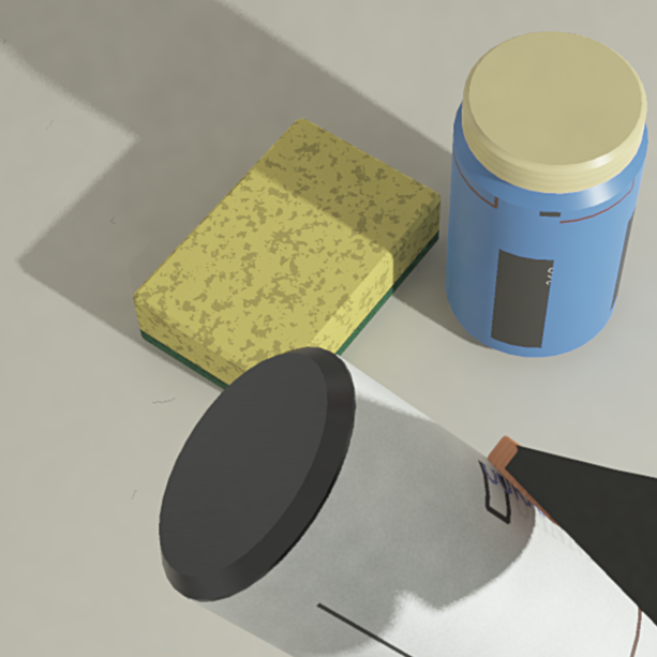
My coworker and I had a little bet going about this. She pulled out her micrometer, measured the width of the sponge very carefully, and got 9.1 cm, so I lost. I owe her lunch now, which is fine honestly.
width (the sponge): 9.1 cm
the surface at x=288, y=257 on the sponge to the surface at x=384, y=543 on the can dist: 36 cm
